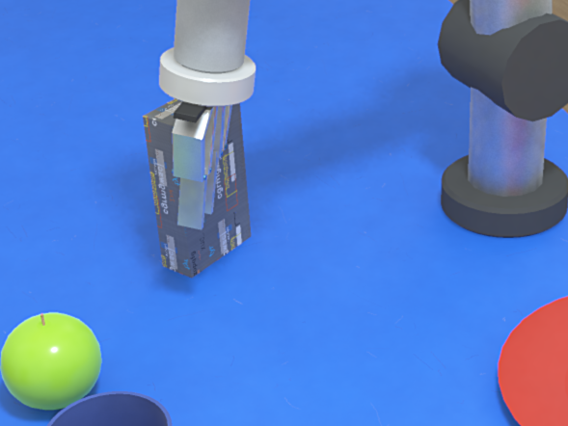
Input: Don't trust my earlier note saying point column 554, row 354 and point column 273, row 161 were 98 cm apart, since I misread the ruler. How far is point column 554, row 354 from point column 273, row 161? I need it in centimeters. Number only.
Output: 46.1
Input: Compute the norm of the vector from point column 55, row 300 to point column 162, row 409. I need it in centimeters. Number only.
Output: 30.3
